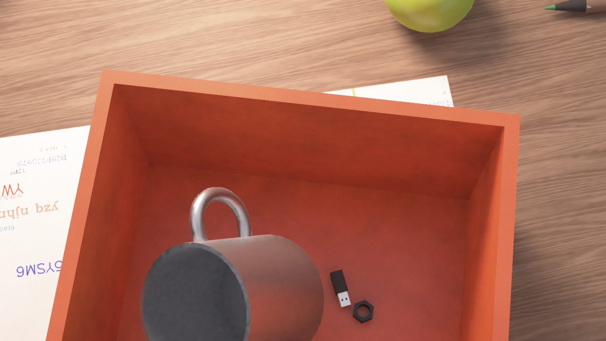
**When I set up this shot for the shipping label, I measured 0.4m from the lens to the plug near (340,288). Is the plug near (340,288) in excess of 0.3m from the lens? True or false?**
true

